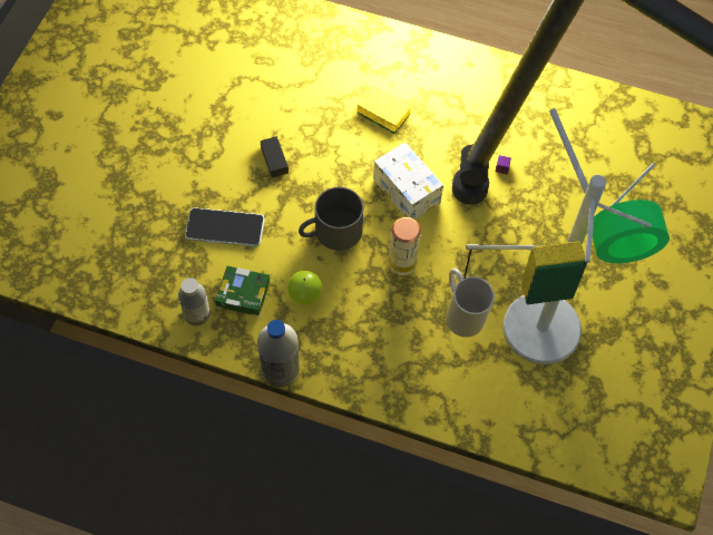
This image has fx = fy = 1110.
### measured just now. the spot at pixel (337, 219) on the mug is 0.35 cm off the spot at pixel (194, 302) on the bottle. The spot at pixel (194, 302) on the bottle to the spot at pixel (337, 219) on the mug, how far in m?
0.35 cm can't be right. It looks like about 0.35m.

